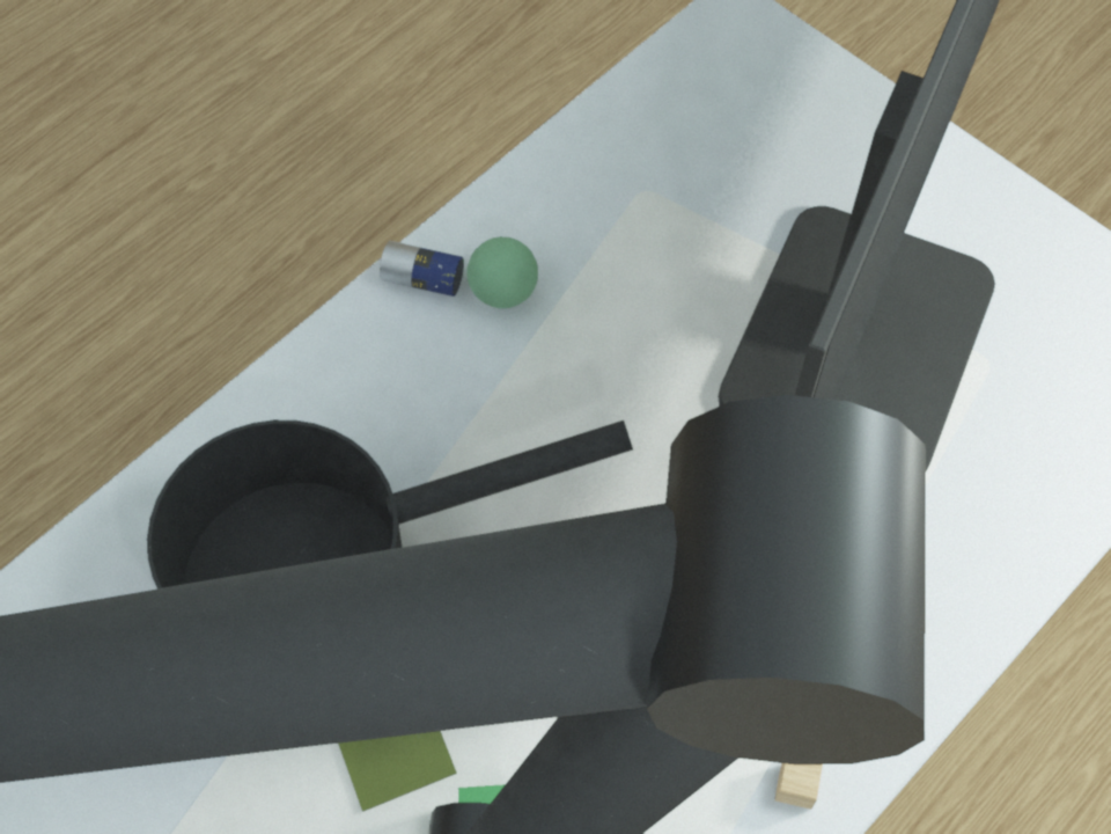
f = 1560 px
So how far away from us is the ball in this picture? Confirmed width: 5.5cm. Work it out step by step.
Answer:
True size = 5.5 cm (given)
Opposite edges: (466, 272), (537, 272)
Size in the image = 537 - 466 = 71 px
Depth = focal length * true size / size in the image = 1560 * 5.5 / 71 = 120.8 cm
